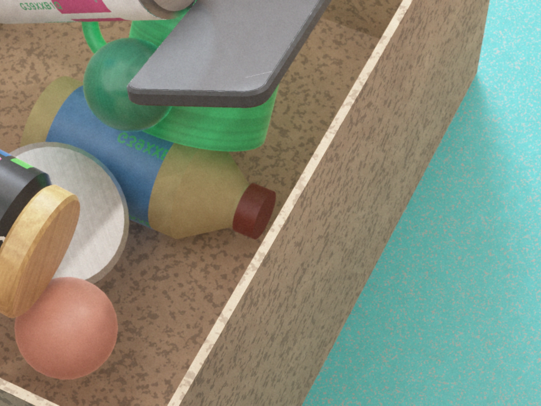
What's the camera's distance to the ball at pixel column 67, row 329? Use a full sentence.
The range from the camera to the ball at pixel column 67, row 329 is 28.5 in.
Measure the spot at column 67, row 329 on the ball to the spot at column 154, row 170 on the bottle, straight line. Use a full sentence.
As the crow flies, the spot at column 67, row 329 on the ball to the spot at column 154, row 170 on the bottle is 4.9 in.
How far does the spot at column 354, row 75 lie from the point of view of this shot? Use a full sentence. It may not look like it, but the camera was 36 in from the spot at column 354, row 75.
The z-distance from the camera to the spot at column 354, row 75 is 36 in.
